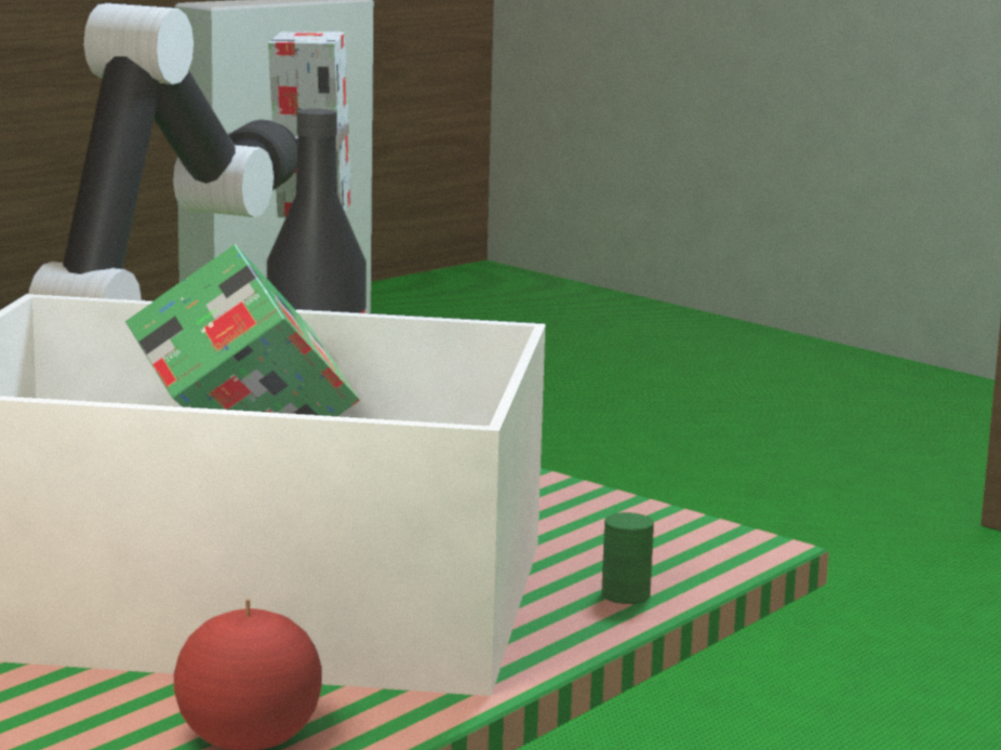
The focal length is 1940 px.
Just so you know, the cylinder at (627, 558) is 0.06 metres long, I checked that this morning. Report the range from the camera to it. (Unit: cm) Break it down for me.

Physical size = 6.0 cm, as given
Opposite edges: (625, 603), (629, 513)
Size in the image = √((629 − 625)² + (603 − 513)²) = 90 px
Distance = focal length × physical size ÷ size in the image = 1940 × 6.0 ÷ 90 = 129.3 cm
